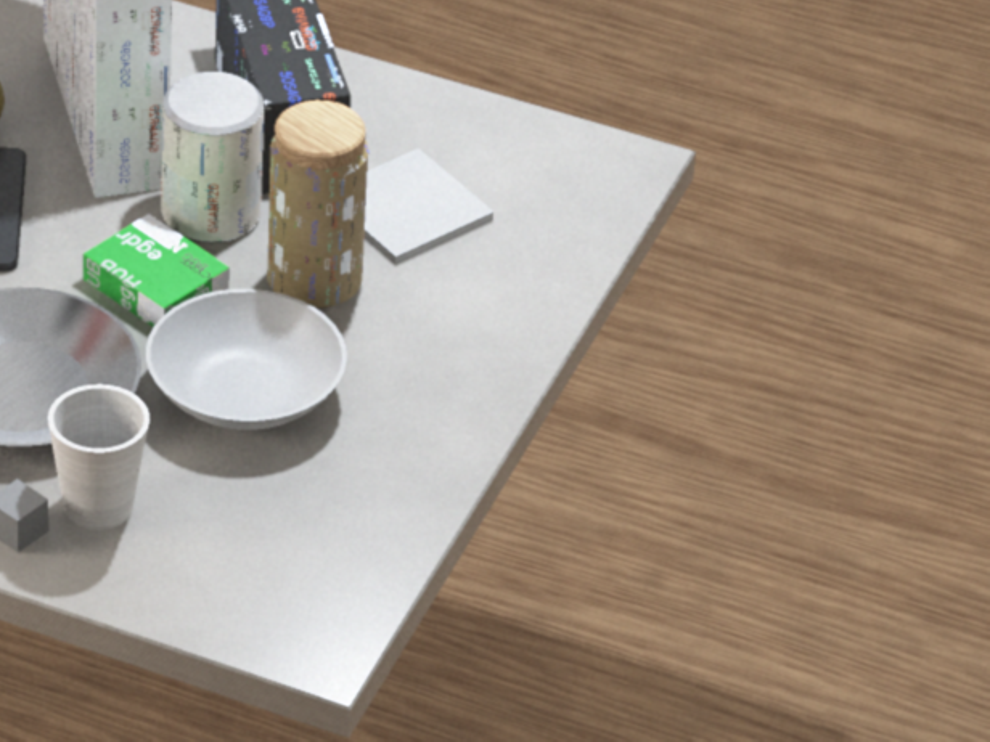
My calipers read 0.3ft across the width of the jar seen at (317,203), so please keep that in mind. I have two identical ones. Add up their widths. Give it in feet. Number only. 0.6
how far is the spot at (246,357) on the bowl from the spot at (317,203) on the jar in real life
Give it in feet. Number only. 0.5
